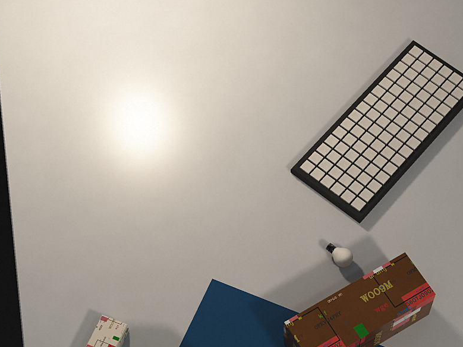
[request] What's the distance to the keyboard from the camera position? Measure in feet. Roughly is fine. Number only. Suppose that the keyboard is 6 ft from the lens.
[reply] 6
